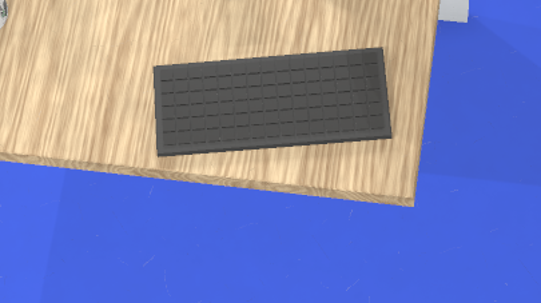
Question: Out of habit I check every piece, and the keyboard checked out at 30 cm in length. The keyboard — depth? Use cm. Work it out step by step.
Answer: Actual span ≈ 30.0 cm (from the question)
Edge pixels: (156, 111), (386, 92)
Apparent span = √((386 − 156)² + (111 − 92)²) = 231 px
Focal length ≈ 2120 px
Depth = focal length × actual span ÷ apparent span = 2120 × 30.0 ÷ 231 = 275.3 cm
